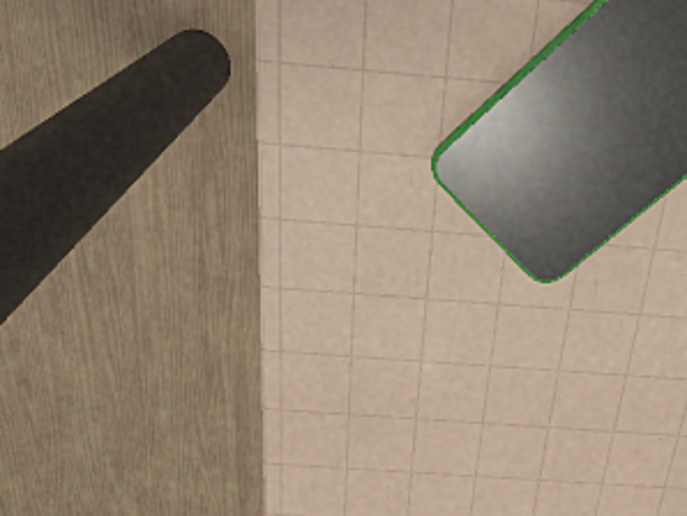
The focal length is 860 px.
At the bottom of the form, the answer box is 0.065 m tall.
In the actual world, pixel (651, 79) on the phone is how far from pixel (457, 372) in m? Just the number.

0.144

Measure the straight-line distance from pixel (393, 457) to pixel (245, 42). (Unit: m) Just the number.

0.92

